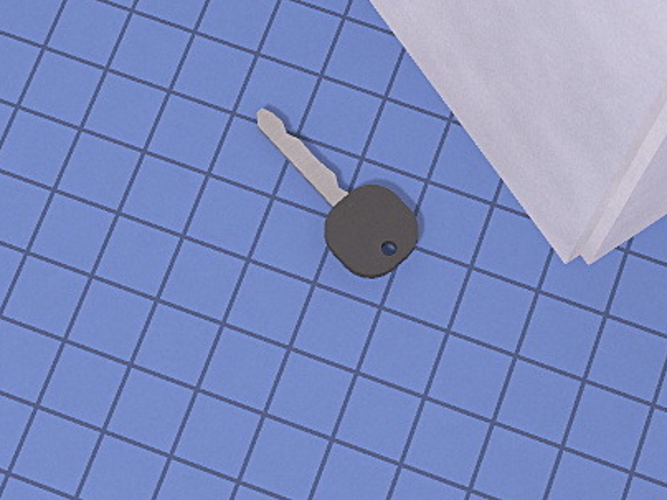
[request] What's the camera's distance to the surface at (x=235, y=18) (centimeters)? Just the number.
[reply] 45.9
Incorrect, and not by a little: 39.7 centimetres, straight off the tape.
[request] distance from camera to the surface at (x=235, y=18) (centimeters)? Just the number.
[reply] 39.7
